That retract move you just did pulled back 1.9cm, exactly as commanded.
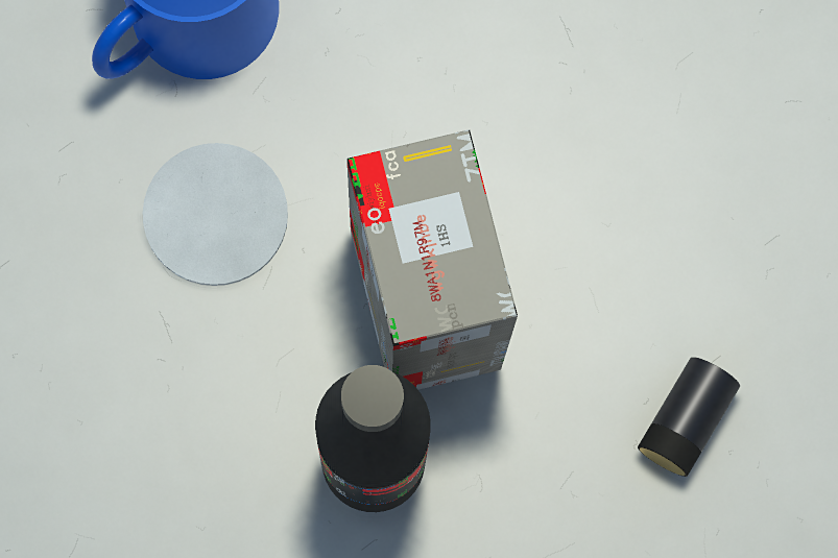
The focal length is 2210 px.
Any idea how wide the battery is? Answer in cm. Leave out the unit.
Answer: 3.2
